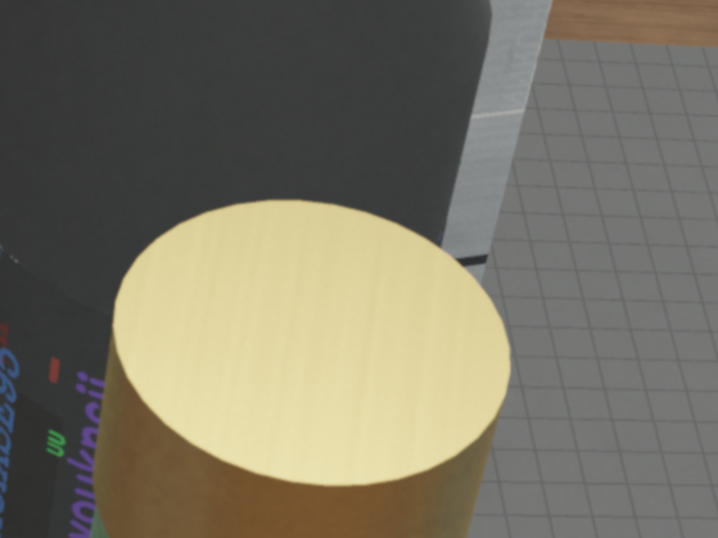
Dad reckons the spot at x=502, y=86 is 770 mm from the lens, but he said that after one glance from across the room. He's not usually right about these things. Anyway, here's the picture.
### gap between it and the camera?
598 mm

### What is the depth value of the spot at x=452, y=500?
228 mm

